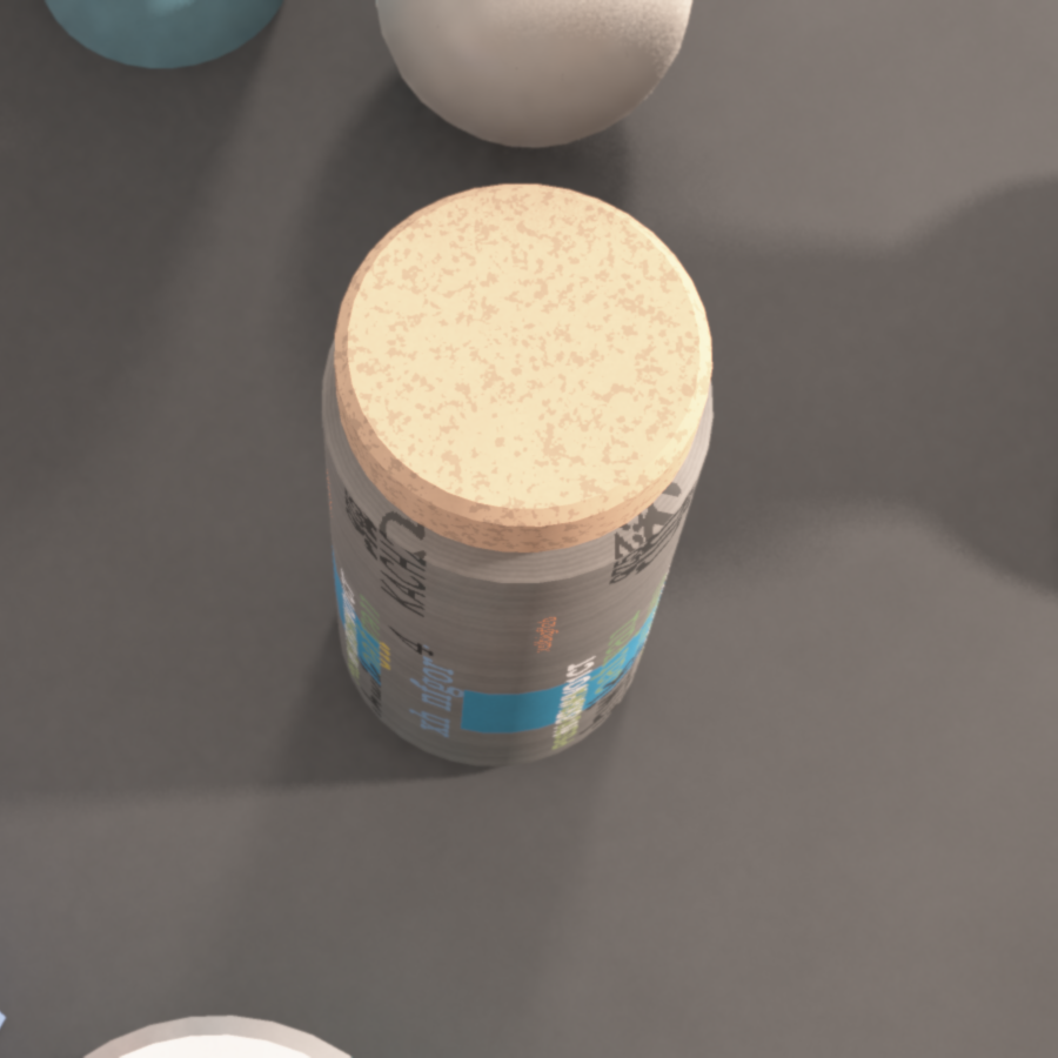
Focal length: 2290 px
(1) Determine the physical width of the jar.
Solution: 58 mm
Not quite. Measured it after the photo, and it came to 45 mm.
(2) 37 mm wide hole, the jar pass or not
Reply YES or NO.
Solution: NO
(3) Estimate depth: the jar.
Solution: 260 mm
